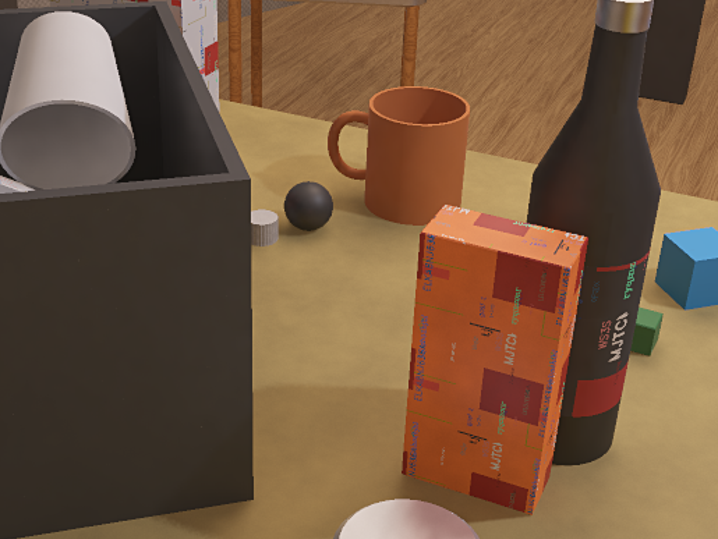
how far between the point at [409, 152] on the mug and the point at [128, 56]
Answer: Approx. 10.3 inches.
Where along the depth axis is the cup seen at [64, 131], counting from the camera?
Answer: Approx. 31.2 inches.
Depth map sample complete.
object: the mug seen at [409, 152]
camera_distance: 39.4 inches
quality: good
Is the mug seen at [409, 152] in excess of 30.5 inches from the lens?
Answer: Yes.
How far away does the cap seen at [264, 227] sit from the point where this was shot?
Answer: Approx. 38.7 inches.
